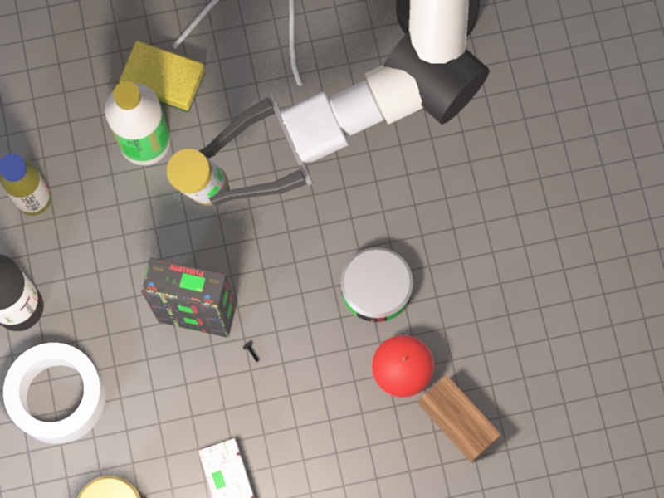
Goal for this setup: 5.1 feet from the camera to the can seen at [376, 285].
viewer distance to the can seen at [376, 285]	6.3 feet
